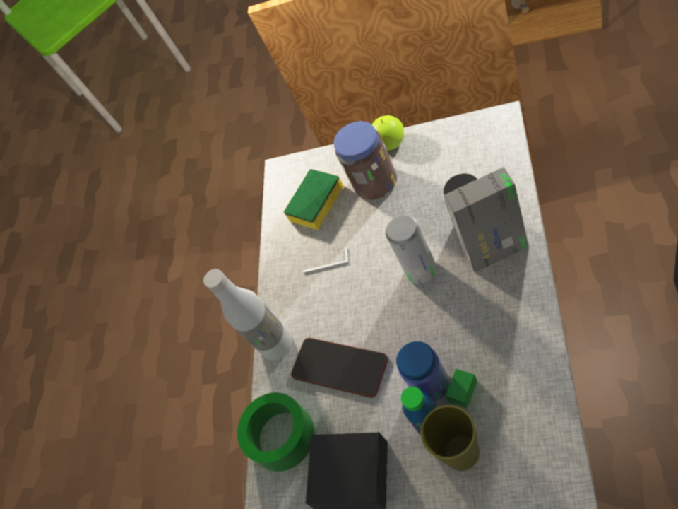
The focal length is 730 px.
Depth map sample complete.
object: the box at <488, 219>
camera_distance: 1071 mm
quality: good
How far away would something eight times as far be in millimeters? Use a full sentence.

That would be 8568 mm.

